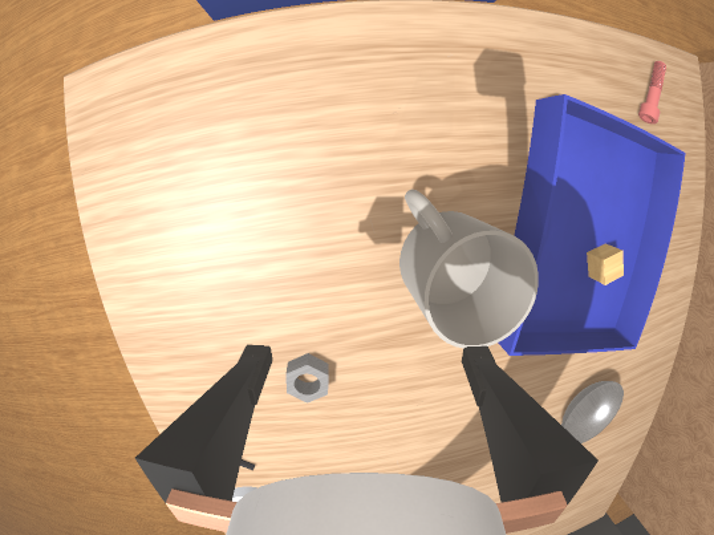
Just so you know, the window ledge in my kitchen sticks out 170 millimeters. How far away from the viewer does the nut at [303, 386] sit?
Approximately 324 millimeters.
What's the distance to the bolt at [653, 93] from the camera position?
254 millimeters from the camera.
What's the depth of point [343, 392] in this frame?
It's roughly 340 millimeters from the lens.
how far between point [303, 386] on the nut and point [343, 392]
approx 42 millimeters
